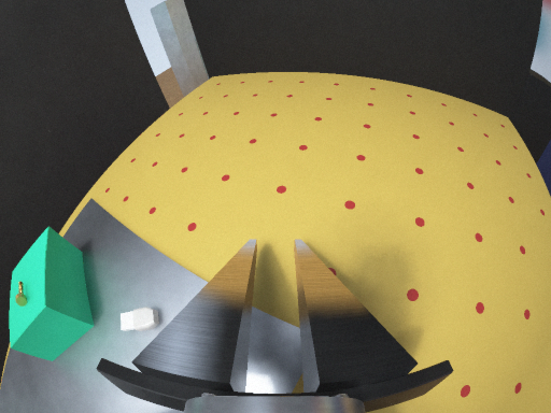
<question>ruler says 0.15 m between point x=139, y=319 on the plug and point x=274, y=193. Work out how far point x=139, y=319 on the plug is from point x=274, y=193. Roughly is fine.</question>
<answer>0.15 m</answer>
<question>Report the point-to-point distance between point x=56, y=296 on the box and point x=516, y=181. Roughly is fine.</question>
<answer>0.47 m</answer>
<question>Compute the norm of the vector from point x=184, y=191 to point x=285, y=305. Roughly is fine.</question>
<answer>0.15 m</answer>
